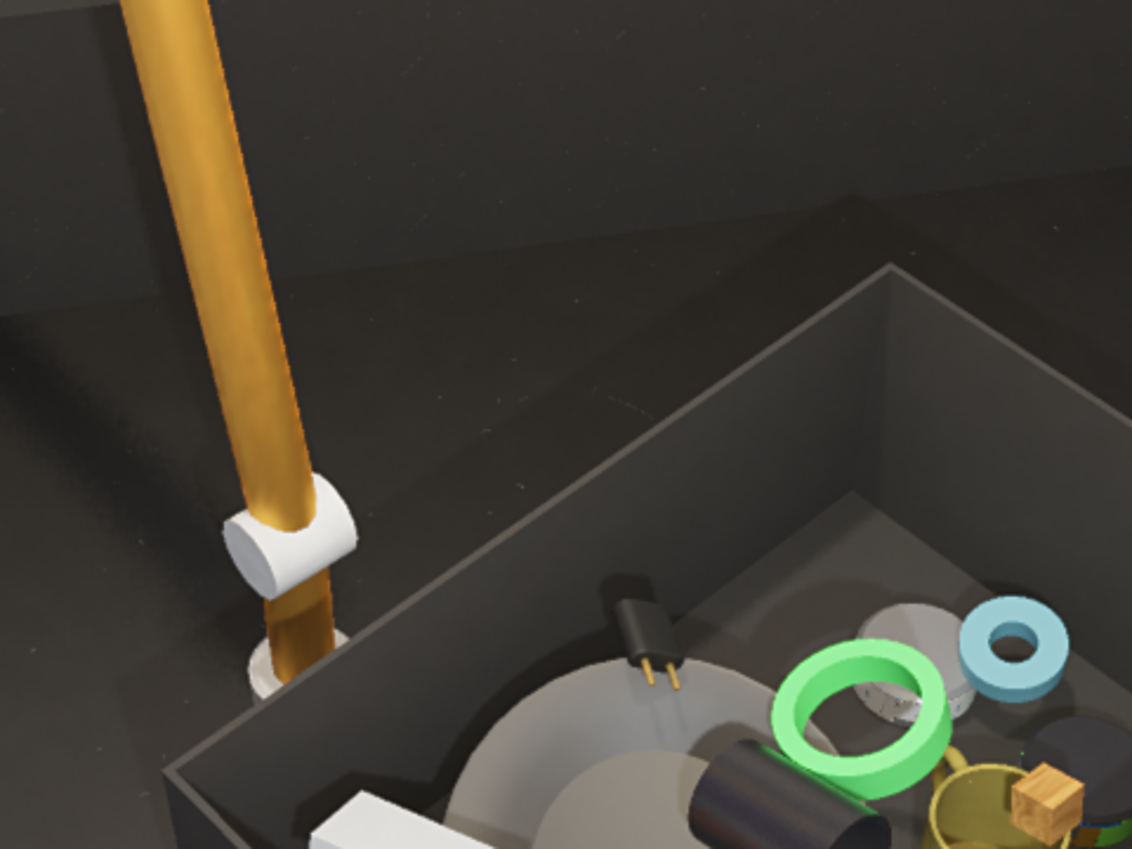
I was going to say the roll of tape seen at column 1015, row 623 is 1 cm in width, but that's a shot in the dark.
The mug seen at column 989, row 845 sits 143 cm from the camera.
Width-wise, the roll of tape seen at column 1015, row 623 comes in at 7 cm.
